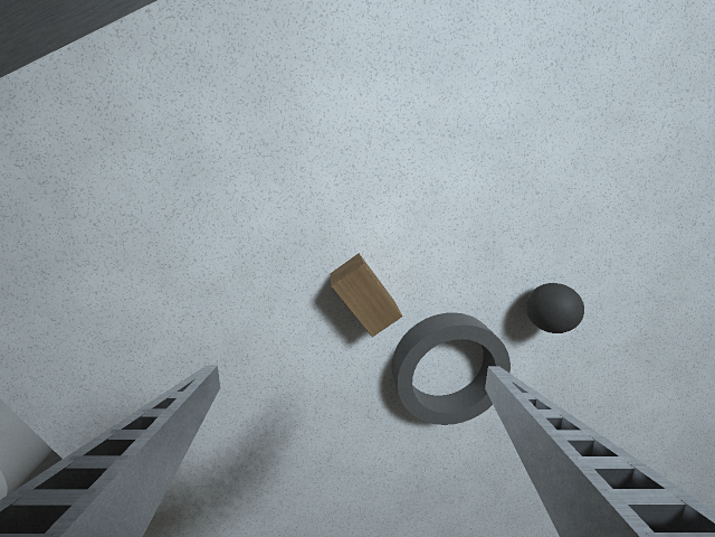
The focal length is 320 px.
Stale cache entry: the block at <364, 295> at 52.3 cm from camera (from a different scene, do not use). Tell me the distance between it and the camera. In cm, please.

Roughly 24.3 cm from the viewpoint.

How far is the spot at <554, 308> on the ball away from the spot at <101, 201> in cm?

approx 35.2 cm

